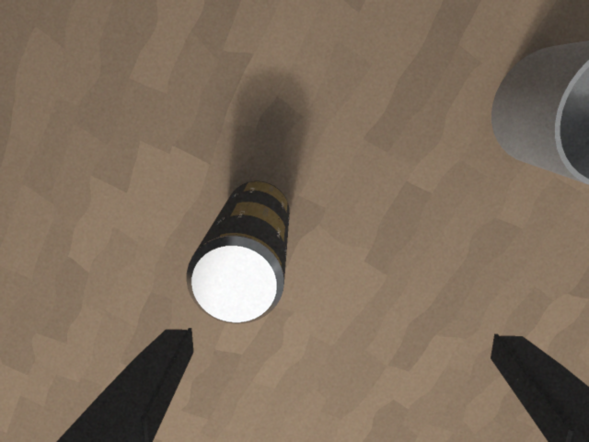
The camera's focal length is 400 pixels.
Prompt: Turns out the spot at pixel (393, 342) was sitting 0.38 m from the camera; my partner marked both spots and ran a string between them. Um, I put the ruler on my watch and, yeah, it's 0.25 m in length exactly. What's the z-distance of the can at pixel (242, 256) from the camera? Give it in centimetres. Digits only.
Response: 20.8

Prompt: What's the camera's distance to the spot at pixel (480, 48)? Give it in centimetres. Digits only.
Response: 29.7

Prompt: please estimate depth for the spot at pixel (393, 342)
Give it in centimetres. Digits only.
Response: 38

